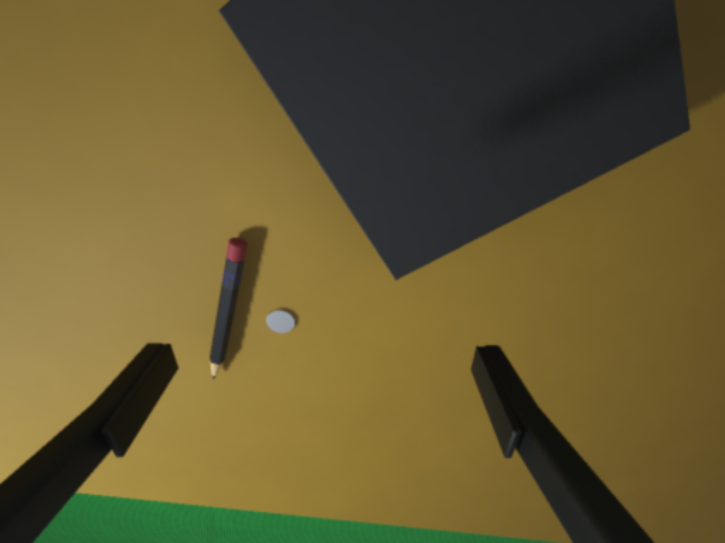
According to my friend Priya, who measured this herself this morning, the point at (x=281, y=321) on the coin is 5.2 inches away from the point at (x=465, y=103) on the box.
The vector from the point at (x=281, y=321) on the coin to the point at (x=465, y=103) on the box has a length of 5.2 inches.
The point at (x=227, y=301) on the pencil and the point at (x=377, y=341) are 3.2 inches apart.
